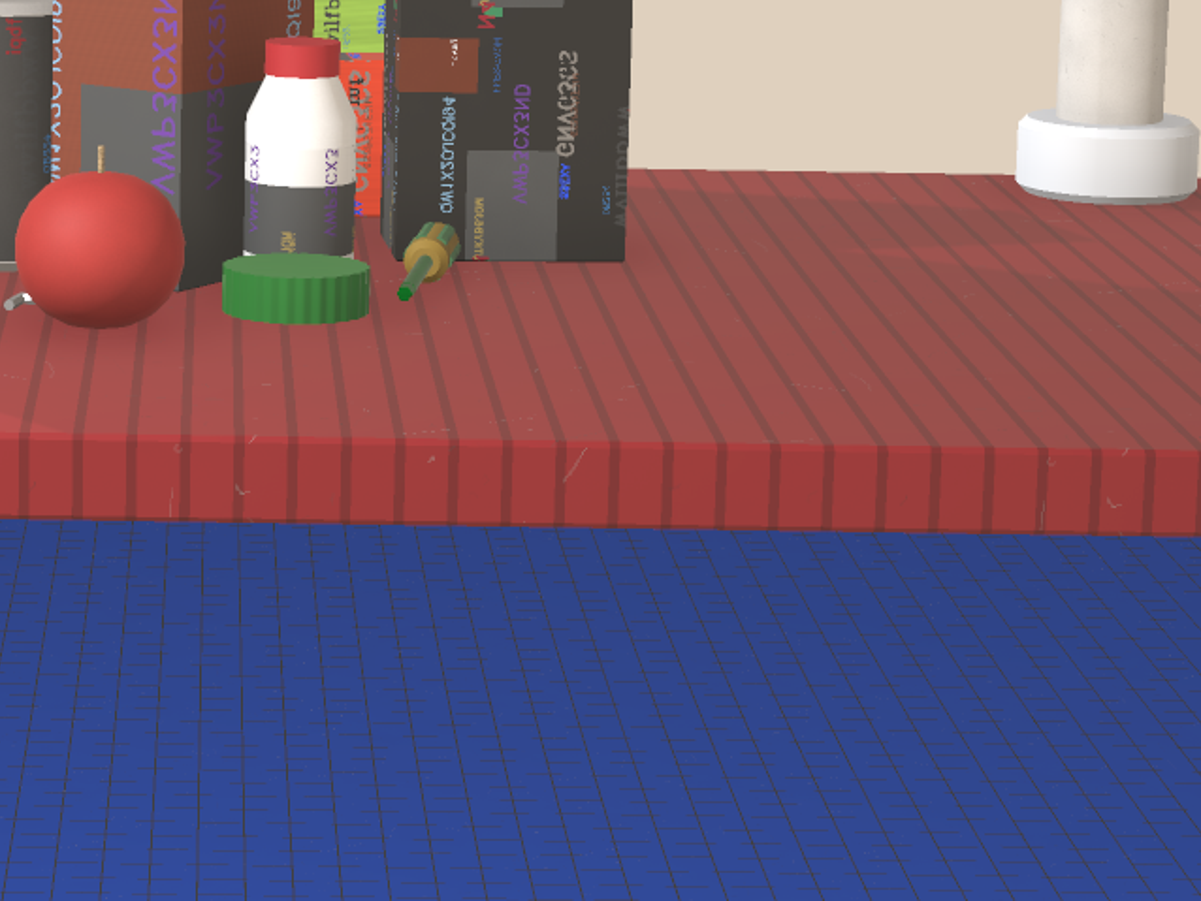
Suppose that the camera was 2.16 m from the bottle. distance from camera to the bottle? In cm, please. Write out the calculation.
Depth = 216.0 cm (your figure)
So the depth is 216.0 cm.
